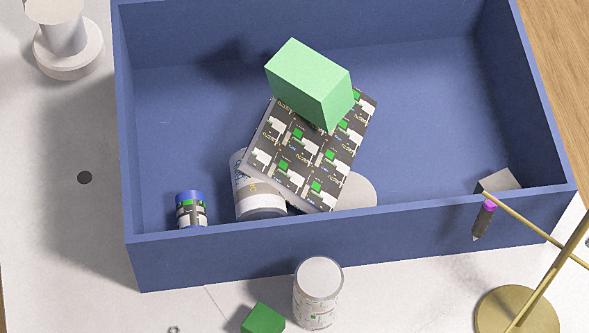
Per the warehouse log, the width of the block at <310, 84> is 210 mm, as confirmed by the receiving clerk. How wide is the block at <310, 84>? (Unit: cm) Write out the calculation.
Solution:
True size = 21.0 cm (given)
There's nothing to calculate: the width is 21.0 cm.
